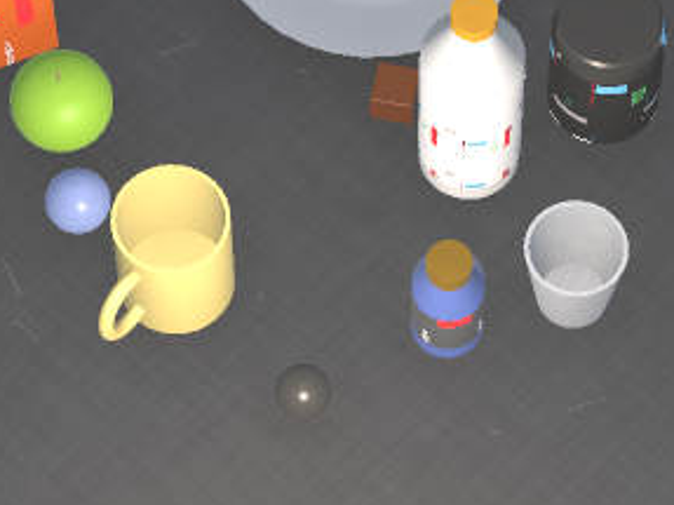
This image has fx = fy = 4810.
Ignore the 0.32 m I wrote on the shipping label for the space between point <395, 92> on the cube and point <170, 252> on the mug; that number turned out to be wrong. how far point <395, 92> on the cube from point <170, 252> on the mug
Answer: 0.18 m
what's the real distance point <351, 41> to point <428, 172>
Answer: 0.11 m
